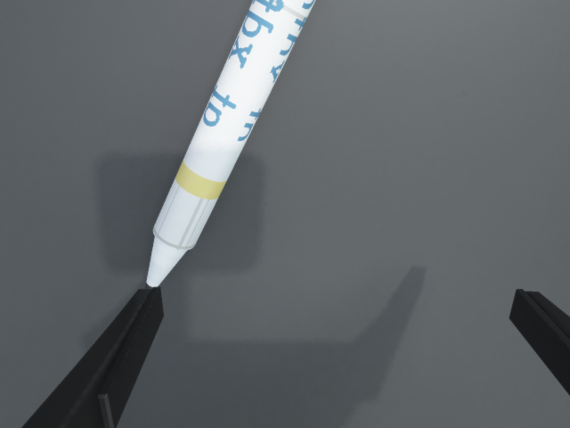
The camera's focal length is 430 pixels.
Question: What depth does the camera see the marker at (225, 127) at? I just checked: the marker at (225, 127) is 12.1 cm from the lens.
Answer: 12.1 cm

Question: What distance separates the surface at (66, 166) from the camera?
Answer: approx. 14.2 cm

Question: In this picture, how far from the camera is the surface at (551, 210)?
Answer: approx. 14.6 cm

